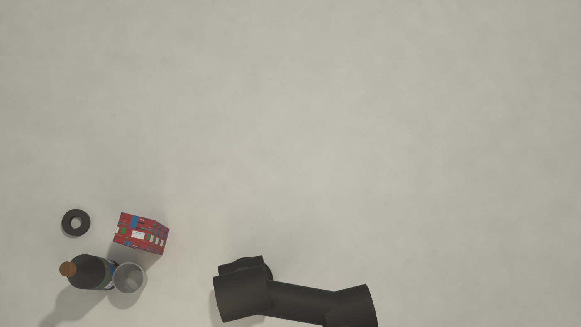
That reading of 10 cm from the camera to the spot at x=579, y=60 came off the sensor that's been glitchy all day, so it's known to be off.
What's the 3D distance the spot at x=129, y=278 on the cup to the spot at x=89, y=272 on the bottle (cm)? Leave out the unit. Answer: 22
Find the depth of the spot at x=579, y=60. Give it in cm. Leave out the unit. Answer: 176
